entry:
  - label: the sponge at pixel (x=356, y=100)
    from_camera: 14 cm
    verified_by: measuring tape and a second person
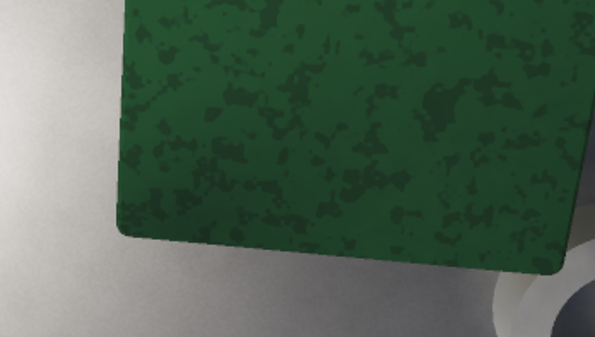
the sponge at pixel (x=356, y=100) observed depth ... 14 cm.
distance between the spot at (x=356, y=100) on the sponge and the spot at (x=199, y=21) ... 2.5 cm.
